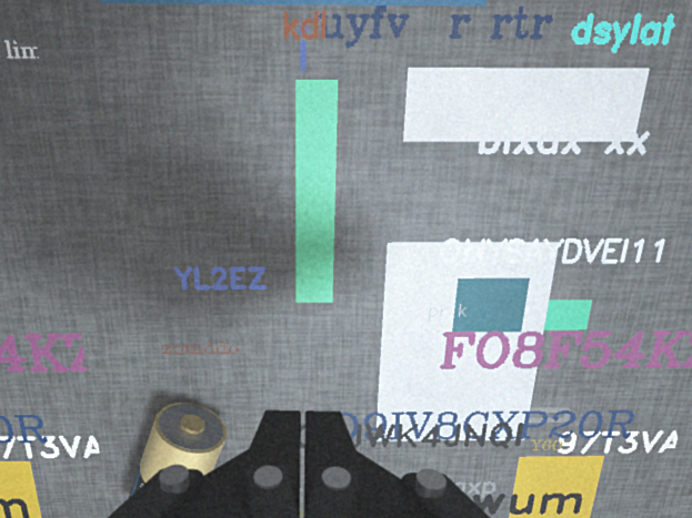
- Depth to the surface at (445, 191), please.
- 6.2in
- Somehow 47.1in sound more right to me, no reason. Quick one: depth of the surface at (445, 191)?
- 6.2in
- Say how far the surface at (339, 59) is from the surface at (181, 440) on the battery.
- 5.3in
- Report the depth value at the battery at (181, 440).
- 5.9in
